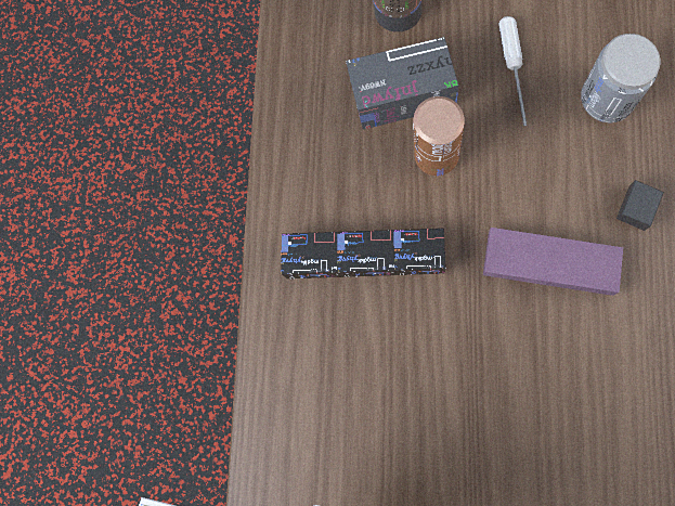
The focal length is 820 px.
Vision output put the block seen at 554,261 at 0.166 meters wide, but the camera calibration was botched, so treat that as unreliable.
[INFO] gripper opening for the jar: 0.062 meters
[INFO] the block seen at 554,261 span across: 0.055 meters
